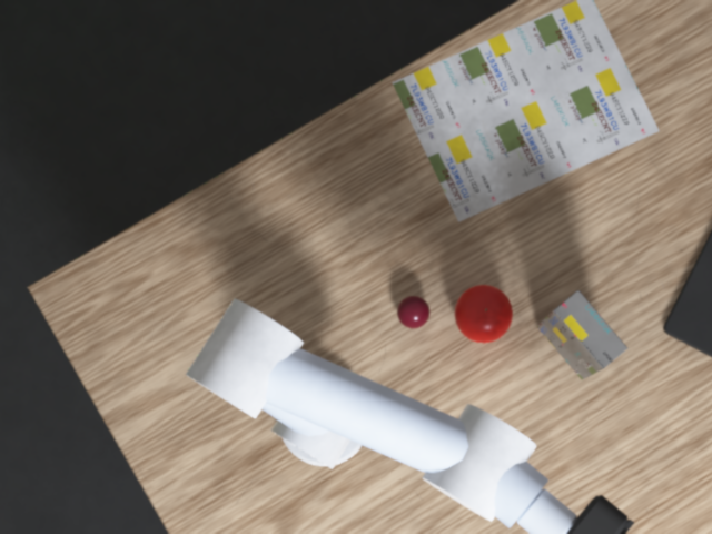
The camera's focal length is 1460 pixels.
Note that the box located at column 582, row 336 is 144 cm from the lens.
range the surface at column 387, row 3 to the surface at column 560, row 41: 72 cm
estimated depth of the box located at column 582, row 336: 144 cm
